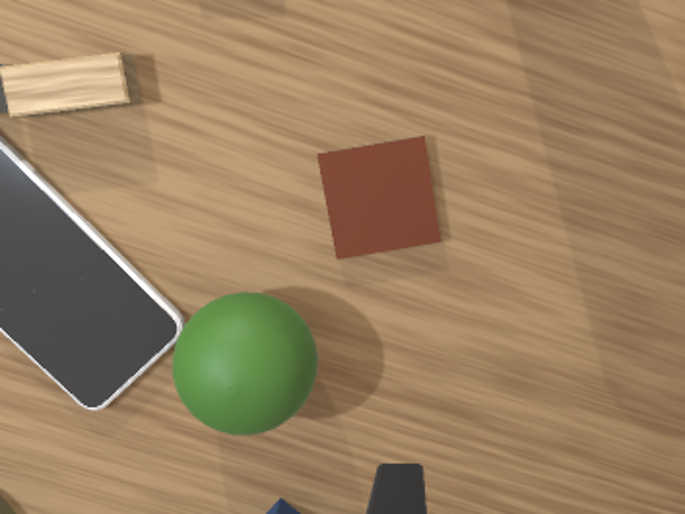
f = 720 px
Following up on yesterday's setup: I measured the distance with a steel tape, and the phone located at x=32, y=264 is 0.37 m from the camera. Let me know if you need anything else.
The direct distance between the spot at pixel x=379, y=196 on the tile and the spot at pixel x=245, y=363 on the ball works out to 0.103 m.
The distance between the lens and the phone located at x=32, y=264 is 0.37 m.
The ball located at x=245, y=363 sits 0.313 m from the camera.
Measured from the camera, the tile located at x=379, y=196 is 0.353 m away.
